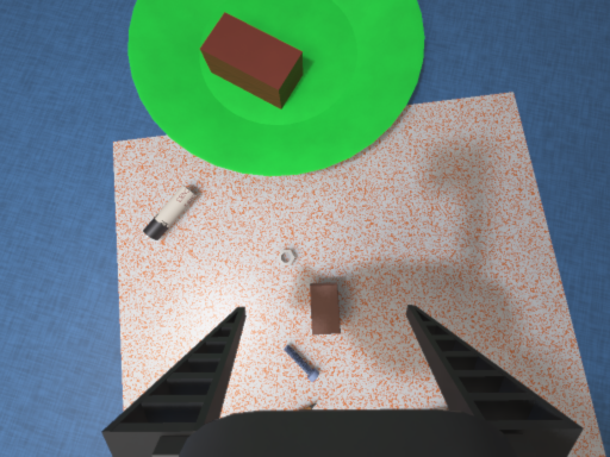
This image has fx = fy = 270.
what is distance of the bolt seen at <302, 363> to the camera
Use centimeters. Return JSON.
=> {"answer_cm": 21.6}
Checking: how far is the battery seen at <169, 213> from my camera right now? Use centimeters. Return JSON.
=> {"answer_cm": 22.6}
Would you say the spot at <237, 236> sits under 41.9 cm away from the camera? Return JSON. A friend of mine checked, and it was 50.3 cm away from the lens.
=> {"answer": false}
